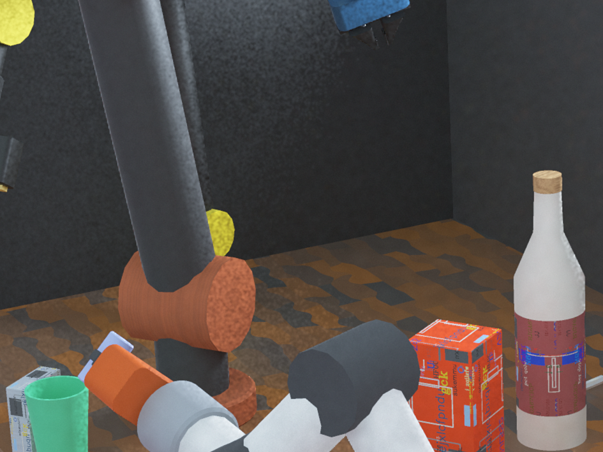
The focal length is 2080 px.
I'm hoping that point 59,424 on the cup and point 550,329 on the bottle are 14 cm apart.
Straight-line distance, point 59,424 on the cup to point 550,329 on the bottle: 53 cm.
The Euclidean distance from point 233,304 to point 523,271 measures 34 cm.
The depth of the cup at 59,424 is 220 cm.
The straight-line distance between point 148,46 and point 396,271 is 77 cm.
